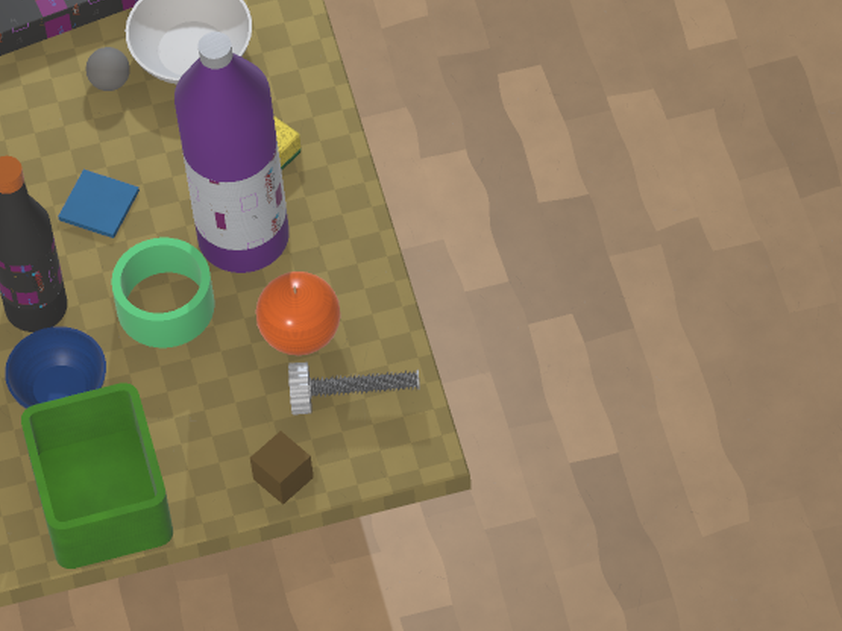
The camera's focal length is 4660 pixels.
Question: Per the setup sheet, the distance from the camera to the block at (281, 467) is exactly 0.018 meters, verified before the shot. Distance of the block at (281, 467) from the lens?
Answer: I think there's been a mix-up: it looks like 4.27 meters, not 0.018 meters.

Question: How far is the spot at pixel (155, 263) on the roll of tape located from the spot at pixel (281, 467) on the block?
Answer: 0.27 meters.

